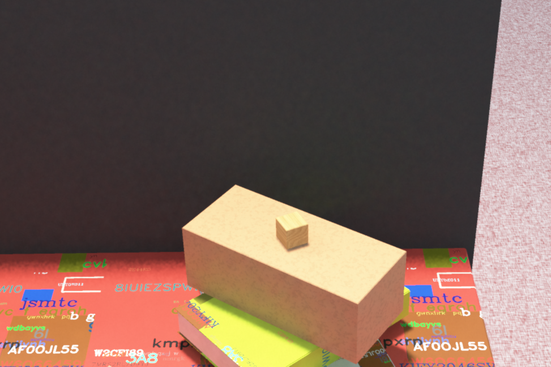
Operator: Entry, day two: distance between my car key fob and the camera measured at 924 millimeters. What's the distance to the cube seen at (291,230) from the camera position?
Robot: 1040 millimeters
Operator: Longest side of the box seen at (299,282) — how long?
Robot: 243 millimeters
